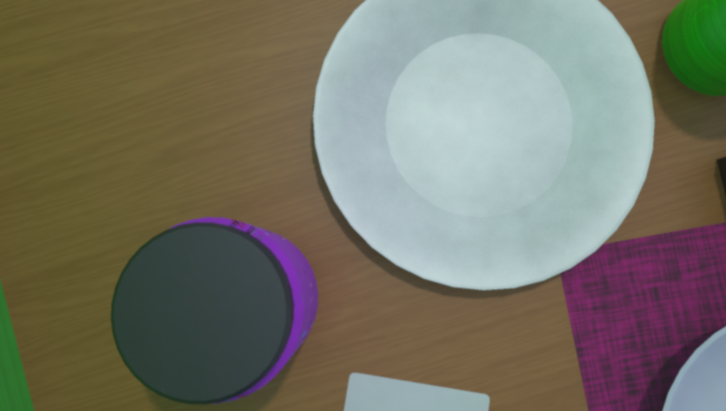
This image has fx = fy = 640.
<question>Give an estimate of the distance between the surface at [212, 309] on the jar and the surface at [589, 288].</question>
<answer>roughly 235 mm</answer>
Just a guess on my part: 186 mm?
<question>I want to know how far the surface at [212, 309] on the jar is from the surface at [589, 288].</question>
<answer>roughly 235 mm</answer>
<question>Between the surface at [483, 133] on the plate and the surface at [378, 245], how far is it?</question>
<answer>roughly 98 mm</answer>
